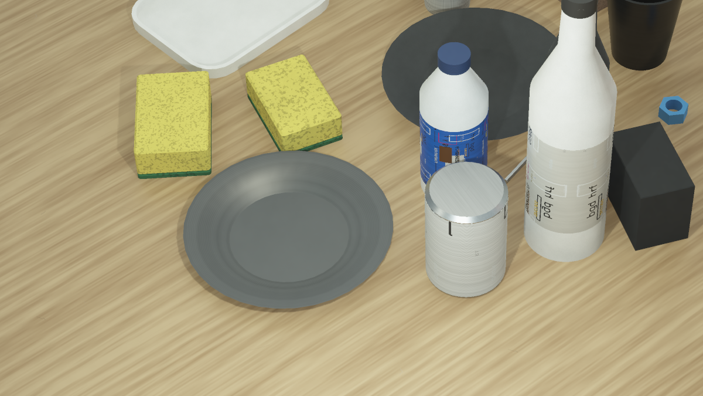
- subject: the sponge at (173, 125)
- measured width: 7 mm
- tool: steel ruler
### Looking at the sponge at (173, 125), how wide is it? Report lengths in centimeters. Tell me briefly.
About 7 cm, going by the photo. Is 7 mm a typo?

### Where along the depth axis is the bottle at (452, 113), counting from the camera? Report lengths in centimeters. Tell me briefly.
The camera is 177 cm from the bottle at (452, 113).

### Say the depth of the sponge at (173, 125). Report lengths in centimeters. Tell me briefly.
It's roughly 189 cm from the lens.

